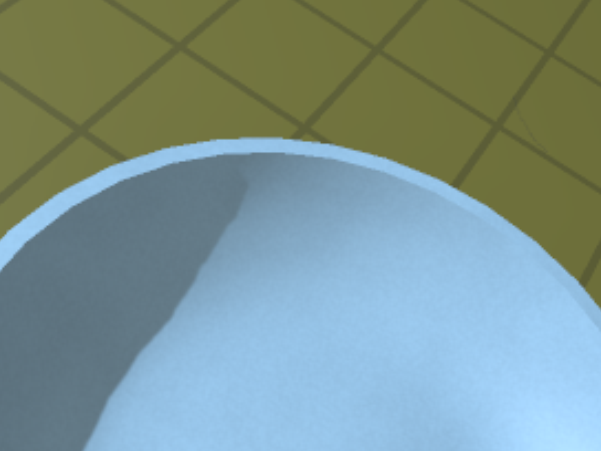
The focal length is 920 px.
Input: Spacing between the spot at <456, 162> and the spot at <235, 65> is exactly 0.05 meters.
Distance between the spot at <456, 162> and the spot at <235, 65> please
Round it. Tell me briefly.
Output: From what you told me, 0.05 meters.
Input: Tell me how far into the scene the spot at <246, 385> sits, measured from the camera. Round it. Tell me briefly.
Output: It's 0.15 meters away.
